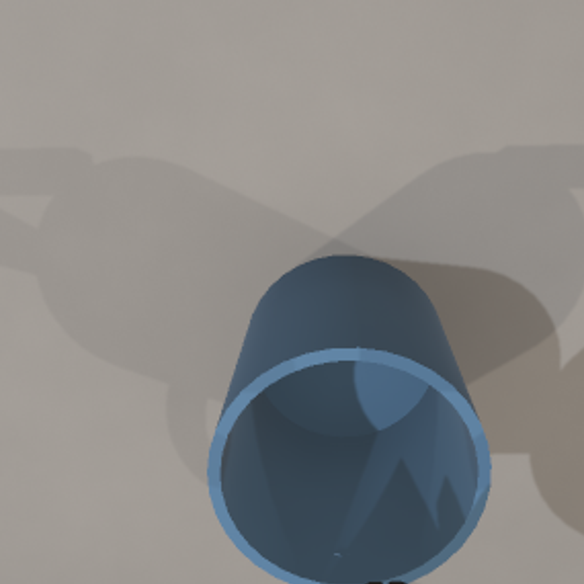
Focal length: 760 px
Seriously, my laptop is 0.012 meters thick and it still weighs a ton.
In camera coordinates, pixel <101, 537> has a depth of 0.277 meters.
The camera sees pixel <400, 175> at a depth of 0.233 meters.
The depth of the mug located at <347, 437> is 0.254 meters.
